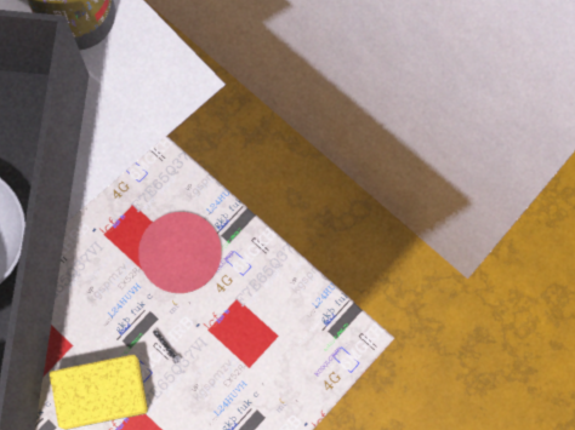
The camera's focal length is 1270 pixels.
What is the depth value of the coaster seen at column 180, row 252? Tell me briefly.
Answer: 1.34m or so.
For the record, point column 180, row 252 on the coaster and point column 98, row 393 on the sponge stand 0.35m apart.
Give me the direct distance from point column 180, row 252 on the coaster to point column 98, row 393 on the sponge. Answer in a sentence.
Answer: It comes to 0.35m.
